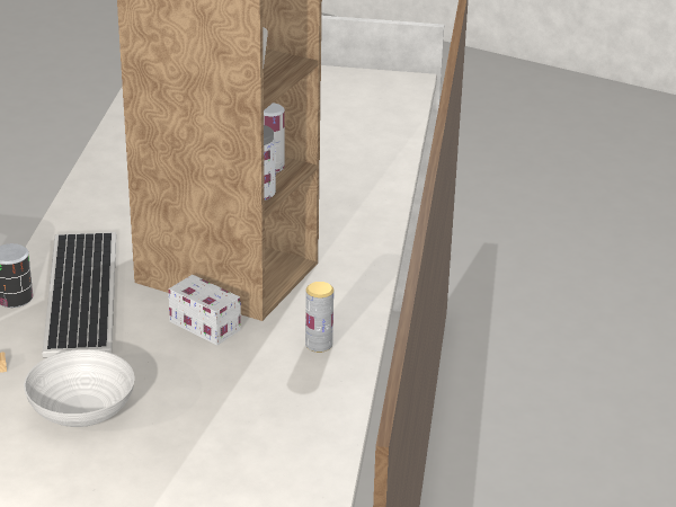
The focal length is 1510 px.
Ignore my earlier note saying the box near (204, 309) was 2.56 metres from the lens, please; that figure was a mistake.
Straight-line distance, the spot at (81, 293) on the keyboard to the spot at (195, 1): 0.68 metres.
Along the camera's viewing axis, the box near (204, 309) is 2.9 metres out.
